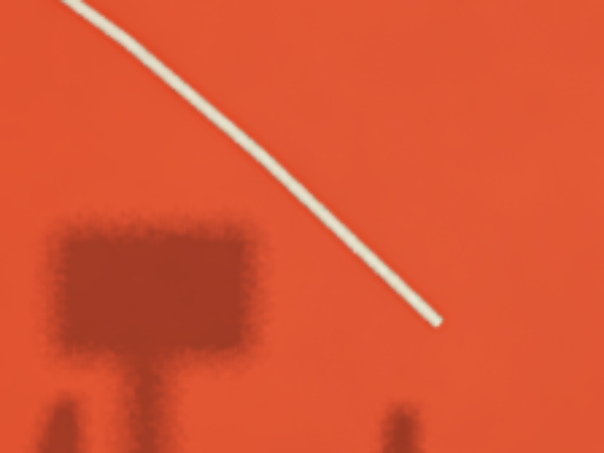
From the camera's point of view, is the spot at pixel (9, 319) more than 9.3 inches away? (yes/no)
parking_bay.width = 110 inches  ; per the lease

Yes

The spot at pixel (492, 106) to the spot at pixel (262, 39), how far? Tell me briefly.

3.3 inches

